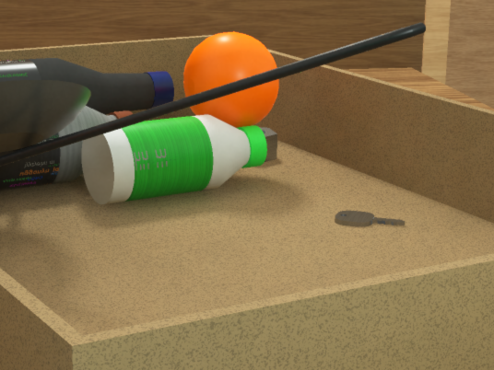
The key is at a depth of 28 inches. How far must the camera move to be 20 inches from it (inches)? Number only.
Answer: 8
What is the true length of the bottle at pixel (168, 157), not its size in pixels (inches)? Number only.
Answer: 4.6
